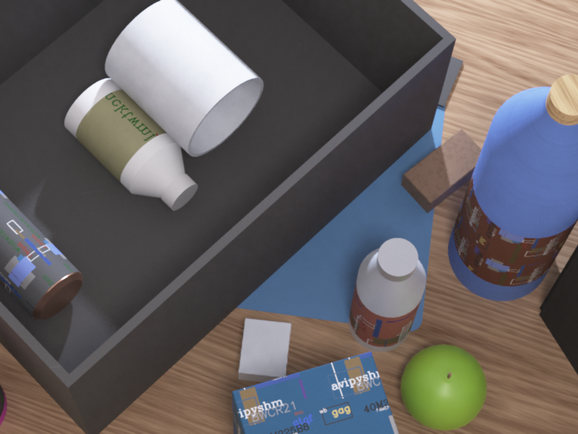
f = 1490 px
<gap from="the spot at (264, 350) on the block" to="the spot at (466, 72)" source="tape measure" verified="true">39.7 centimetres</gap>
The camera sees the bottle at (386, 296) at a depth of 139 centimetres.
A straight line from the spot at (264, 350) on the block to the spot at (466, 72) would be 39.7 centimetres long.
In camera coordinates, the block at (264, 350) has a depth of 150.5 centimetres.
